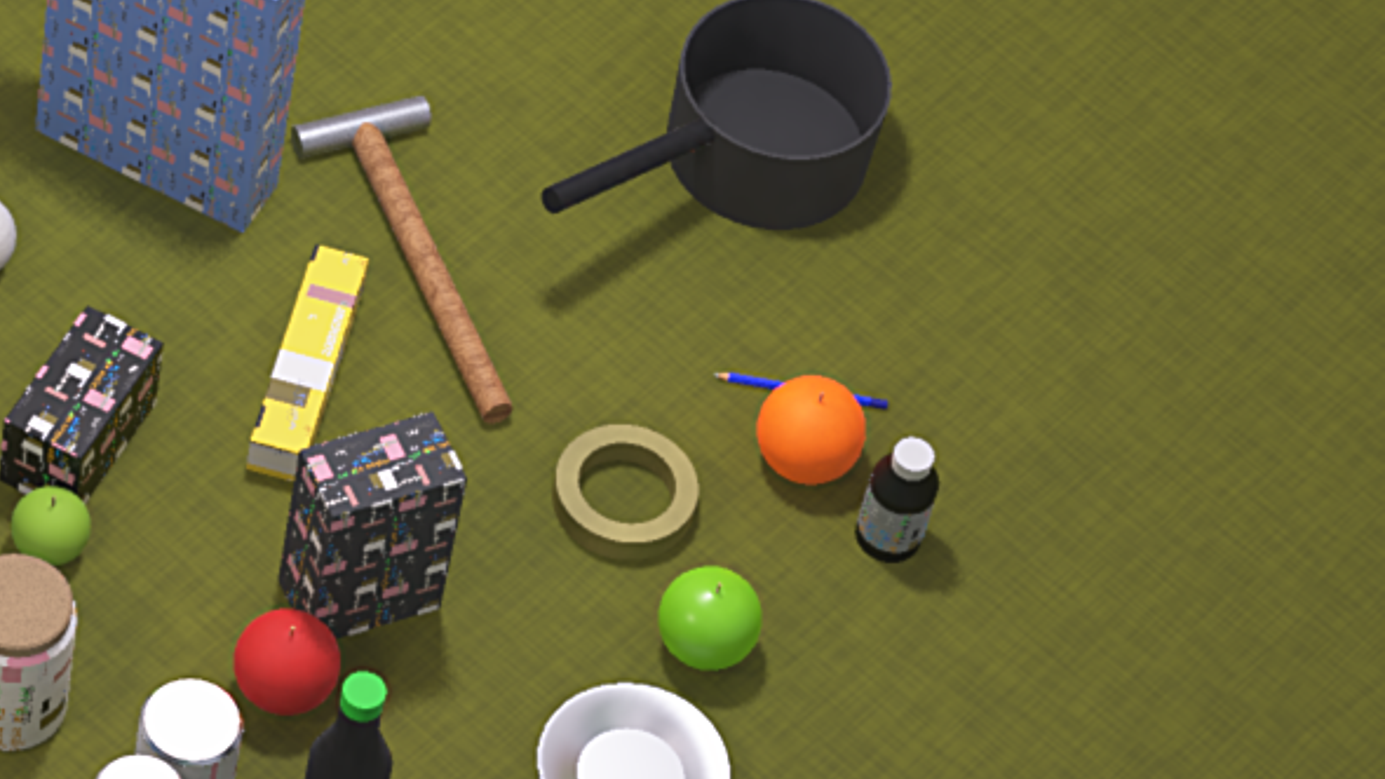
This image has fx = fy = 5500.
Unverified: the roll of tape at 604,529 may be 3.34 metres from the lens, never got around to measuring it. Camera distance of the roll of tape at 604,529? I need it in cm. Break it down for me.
Actual size ≈ 10.6 cm
Endpoints: (558, 473), (691, 511)
Size in the image = √((691 - 558)² + (511 - 473)²) = 138 px
Distance = focal length × actual size / size in the image = 5500 × 10.6 / 138 = 422.5 cm
